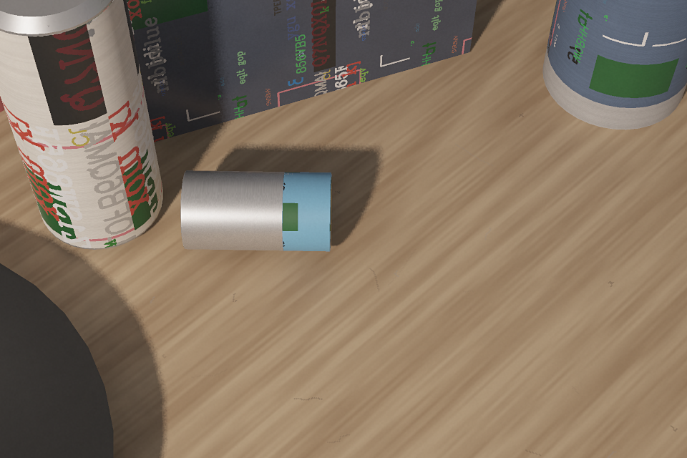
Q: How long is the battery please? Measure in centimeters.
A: Around 6.1 centimeters.
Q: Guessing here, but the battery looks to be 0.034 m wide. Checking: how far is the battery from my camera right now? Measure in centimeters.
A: Around 47 centimeters.
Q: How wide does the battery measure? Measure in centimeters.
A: Around 3.2 centimeters.
